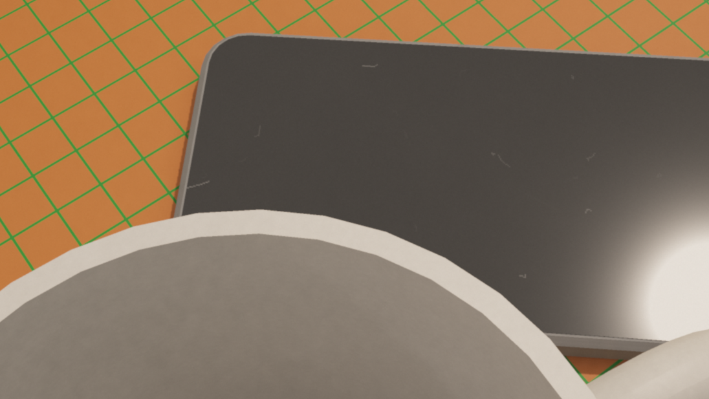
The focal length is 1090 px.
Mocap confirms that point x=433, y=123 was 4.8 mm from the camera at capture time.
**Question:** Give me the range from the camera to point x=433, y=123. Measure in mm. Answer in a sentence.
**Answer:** I think there's been a mix-up: it looks like 240 mm, not 4.8 mm.

